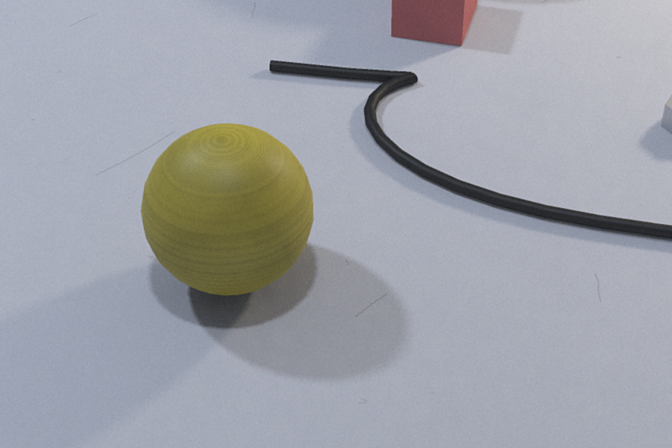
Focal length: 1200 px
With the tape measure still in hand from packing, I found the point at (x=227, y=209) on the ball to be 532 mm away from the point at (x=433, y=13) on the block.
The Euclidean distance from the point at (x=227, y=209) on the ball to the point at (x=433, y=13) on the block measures 532 mm.
